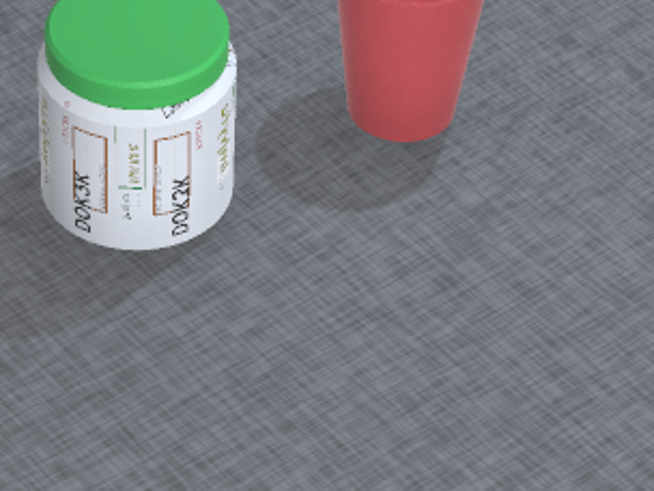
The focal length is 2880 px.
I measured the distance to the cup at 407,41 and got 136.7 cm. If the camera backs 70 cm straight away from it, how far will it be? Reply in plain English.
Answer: That comes to 206.7 cm.
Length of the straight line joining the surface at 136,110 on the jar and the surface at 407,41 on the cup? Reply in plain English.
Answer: Straight line: 14.8 cm.
